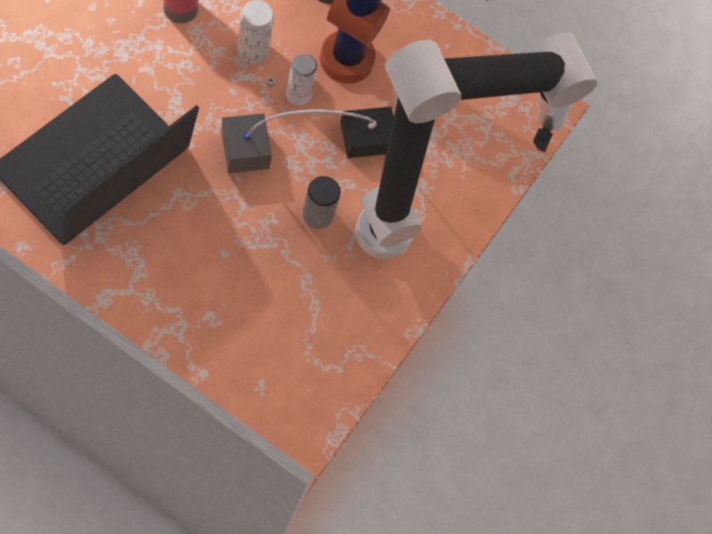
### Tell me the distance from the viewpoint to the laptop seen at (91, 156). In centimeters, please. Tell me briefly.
Its depth is about 274 centimetres.

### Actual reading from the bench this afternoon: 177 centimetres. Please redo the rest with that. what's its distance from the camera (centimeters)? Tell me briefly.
It's 177 centimetres away.

